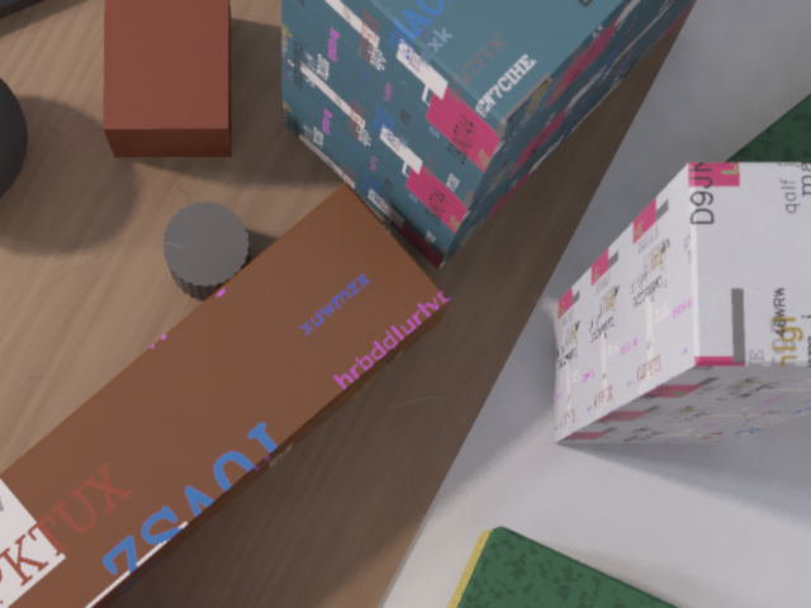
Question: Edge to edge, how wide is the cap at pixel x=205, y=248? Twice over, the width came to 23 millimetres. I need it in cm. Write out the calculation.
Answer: Real size = 2.3 cm (your figure)
No estimate is needed, so the answer is 2.3 cm.
